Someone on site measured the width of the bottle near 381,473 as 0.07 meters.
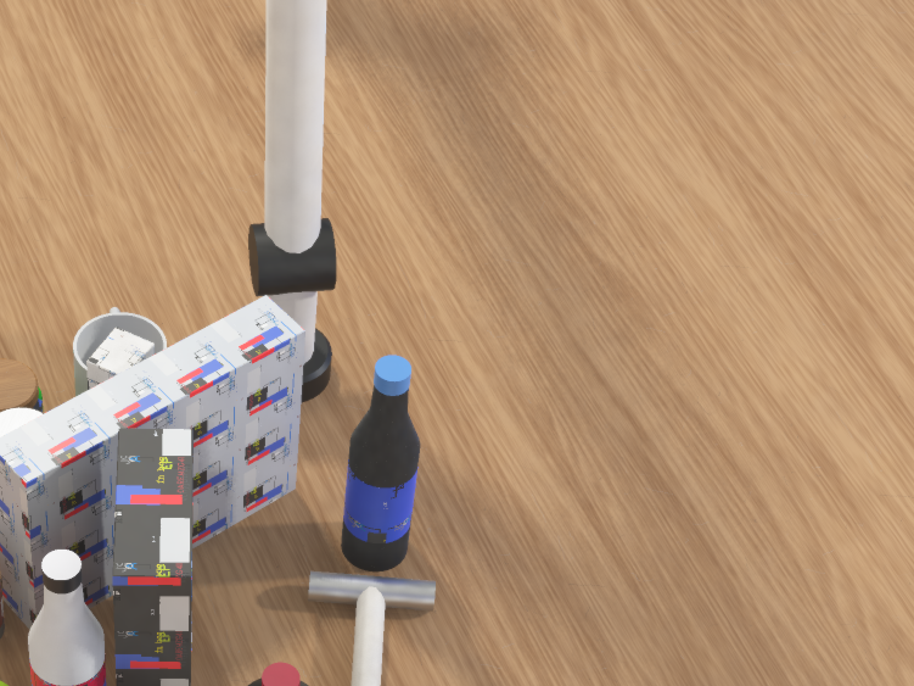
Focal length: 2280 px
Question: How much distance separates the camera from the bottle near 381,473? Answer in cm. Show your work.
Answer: Actual size ≈ 7.0 cm, as given
Opposite edges: (348, 459), (417, 466)
Size in pixels = √((417 - 348)² + (466 - 459)²) = 69 px
Depth = focal length · actual size / size in pixels = 2280 · 7.0 / 69 = 231.3 cm
